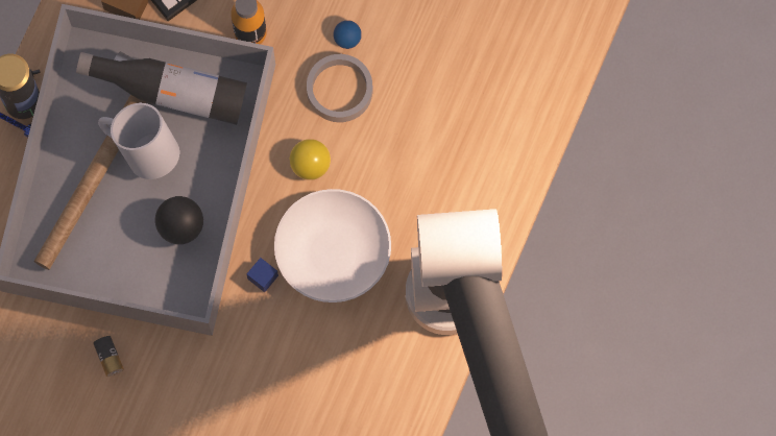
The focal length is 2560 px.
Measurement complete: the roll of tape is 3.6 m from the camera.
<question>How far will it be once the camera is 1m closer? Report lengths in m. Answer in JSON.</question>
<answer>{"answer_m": 2.6}</answer>
